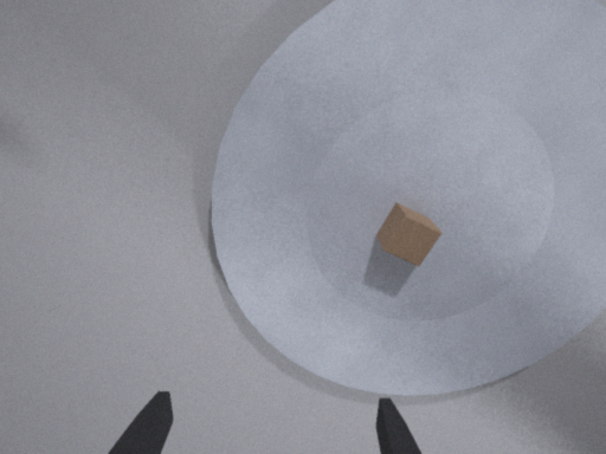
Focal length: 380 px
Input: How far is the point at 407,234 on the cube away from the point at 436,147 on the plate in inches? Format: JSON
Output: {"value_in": 2}
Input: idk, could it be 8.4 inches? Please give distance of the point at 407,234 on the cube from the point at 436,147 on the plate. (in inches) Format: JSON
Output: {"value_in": 2}
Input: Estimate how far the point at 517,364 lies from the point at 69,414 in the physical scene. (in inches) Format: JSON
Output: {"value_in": 12.5}
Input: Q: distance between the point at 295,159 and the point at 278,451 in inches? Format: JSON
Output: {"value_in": 9.1}
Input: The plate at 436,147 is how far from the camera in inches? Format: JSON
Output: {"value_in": 8.1}
